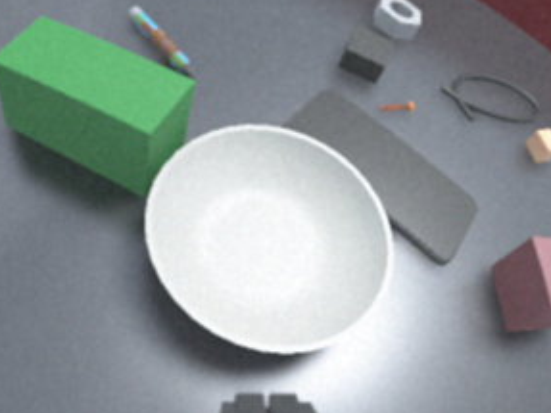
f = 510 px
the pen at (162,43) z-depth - 356 millimeters
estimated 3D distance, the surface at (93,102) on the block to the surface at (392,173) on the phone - 200 millimeters
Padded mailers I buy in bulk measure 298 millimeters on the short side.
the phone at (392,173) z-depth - 347 millimeters
